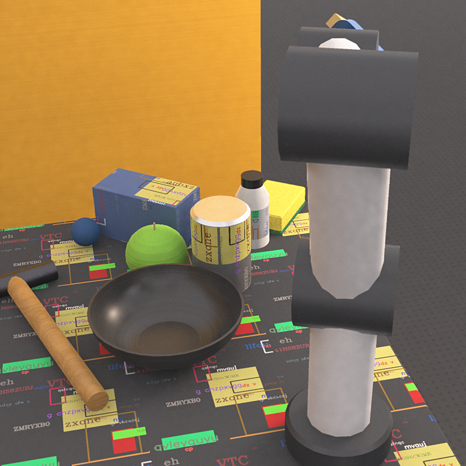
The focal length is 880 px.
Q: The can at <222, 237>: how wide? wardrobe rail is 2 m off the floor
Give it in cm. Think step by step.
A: Depth: about 108.3 cm
Opposite edges: (191, 244), (250, 243)
Apparent size = sqrt((250 - 191)^2 + (244 - 243)^2) = 59 px
Physical size = depth * apparent size / focal length = 108.3 * 59 / 880 = 7.3 cm
